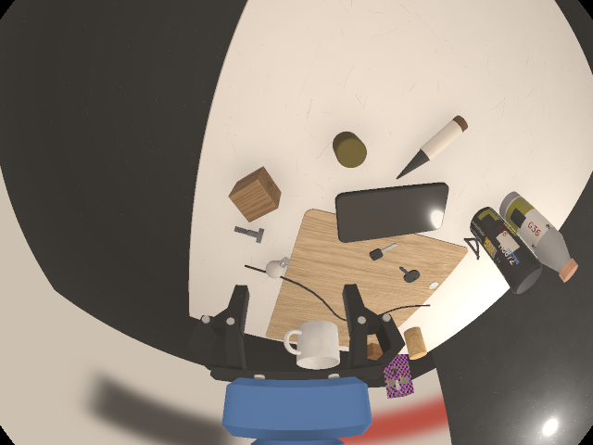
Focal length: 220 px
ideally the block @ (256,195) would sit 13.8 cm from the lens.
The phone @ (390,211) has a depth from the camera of 25.8 cm.
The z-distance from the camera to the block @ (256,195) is 22.1 cm.
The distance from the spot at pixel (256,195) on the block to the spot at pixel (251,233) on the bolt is 7.6 cm.
